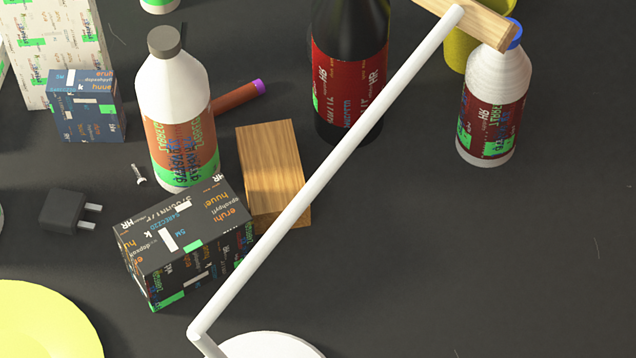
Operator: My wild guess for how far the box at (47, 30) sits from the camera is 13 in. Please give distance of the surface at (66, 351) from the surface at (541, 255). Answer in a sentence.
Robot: It comes to 18.8 in.
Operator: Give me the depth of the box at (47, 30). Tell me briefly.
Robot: 47.8 in from the camera.
